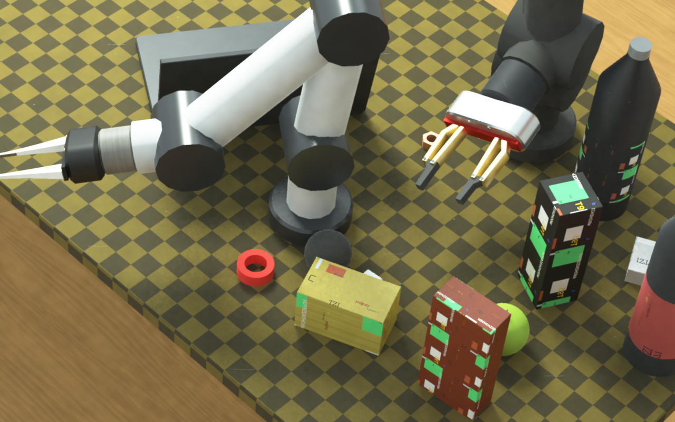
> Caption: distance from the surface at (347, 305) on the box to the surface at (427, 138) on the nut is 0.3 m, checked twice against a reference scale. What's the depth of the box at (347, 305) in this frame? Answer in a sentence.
The distance from the camera to the box at (347, 305) is 1.61 m.
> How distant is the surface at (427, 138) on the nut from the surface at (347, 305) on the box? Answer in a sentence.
In the real scene, the surface at (347, 305) on the box and the surface at (427, 138) on the nut are separated by 0.3 m, point to point.
